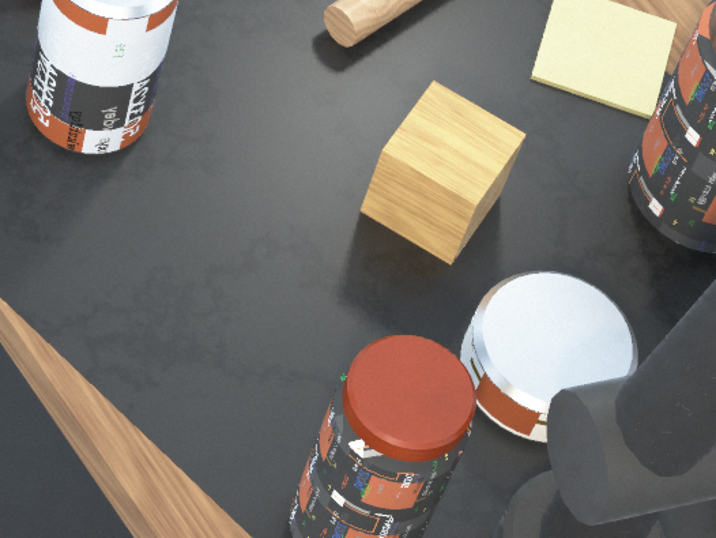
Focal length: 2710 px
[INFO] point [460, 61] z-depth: 148 cm.
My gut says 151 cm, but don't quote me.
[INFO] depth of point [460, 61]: 148 cm.
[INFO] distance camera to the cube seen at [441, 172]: 137 cm.
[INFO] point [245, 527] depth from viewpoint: 130 cm.
